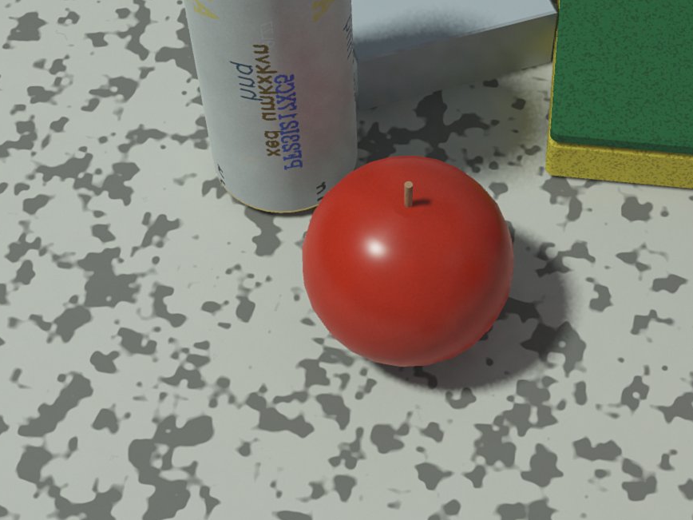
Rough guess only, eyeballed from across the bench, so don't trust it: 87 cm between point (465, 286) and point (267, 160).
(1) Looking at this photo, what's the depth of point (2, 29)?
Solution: 55.4 cm.
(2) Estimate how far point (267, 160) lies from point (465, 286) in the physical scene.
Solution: 9.1 cm.
